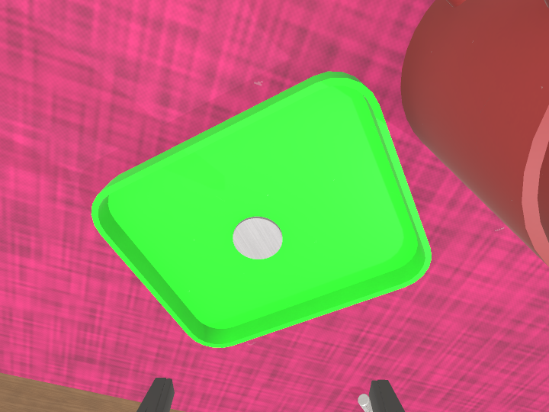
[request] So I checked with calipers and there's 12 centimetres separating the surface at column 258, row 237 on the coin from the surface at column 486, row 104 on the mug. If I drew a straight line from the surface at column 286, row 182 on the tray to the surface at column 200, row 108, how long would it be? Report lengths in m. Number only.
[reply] 0.051
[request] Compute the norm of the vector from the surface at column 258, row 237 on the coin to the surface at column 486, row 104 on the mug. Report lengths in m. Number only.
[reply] 0.12
